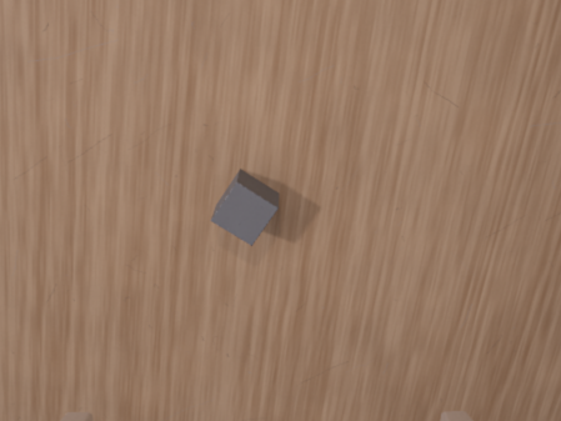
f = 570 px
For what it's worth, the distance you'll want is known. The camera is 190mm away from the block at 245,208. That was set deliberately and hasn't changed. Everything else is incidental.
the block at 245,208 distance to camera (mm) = 190
